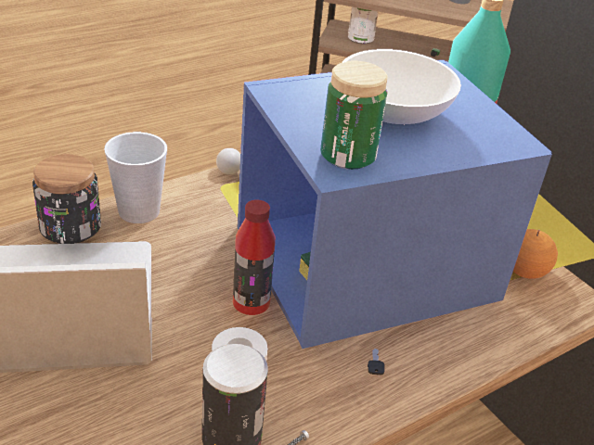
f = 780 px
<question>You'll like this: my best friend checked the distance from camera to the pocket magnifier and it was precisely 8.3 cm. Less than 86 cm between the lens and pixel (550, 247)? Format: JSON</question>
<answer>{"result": false}</answer>
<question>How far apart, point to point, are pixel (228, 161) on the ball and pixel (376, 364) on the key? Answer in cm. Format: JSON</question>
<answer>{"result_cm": 44}</answer>
